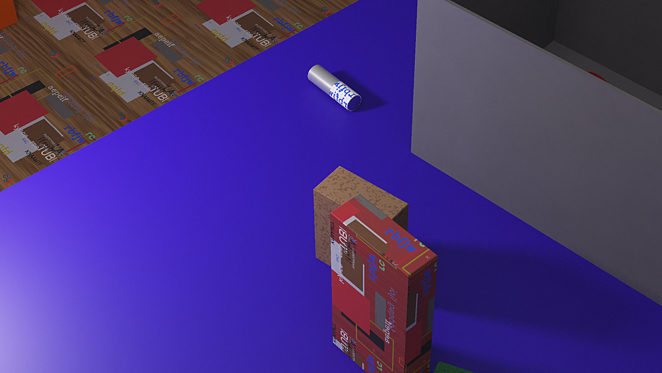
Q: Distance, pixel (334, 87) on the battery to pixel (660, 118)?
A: 435 mm.
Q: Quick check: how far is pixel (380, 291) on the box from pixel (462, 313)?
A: 176 mm.
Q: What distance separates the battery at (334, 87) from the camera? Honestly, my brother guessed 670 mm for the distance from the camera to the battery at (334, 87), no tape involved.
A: 1388 mm.
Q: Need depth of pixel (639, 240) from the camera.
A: 1159 mm.
